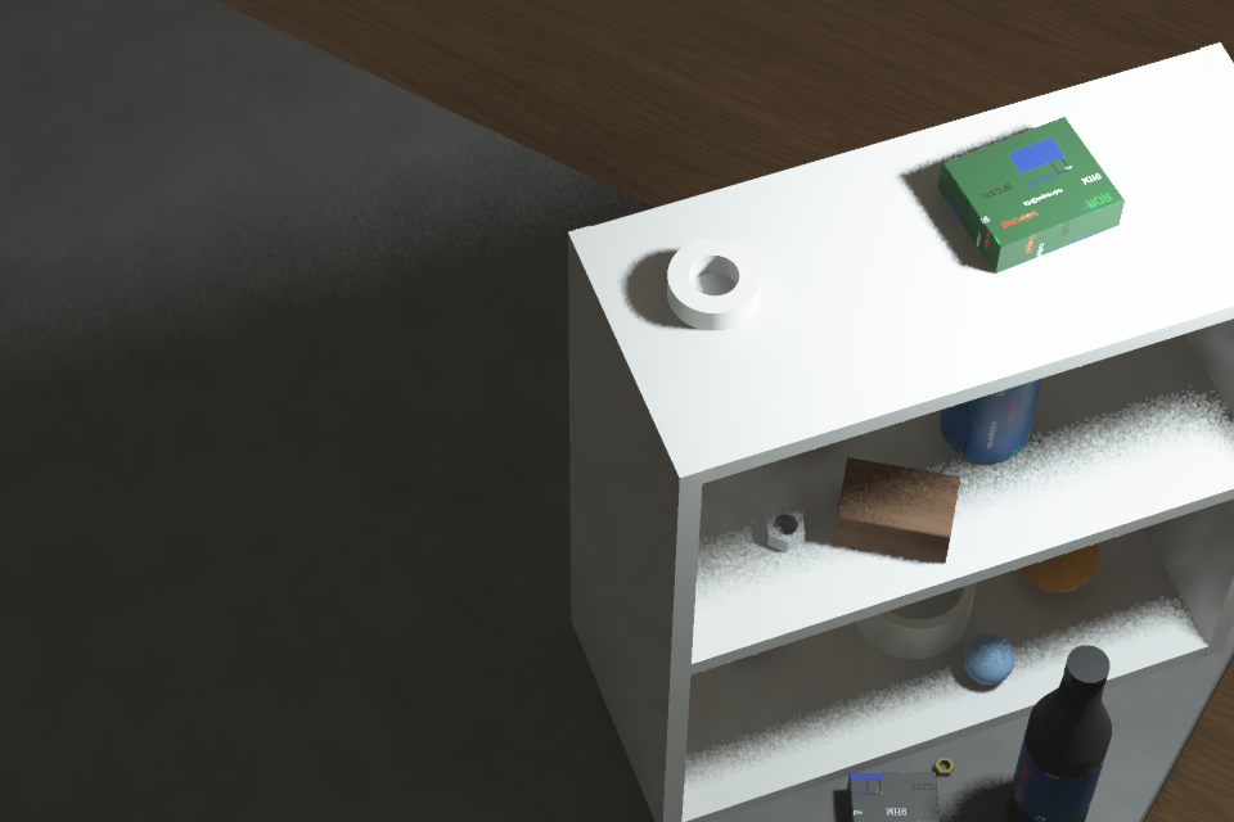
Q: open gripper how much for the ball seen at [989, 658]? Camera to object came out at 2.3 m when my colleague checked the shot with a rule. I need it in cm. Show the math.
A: Distance from the camera = 230.0 cm (as stated)
Edge pixels: (963, 658), (1014, 658)
Span in pixels = 1014 - 963 = 51 px
Focal length ≈ 3000 px
Real span = distance from the camera * span in pixels / focal length = 230.0 * 51 / 3000 = 3.9 cm
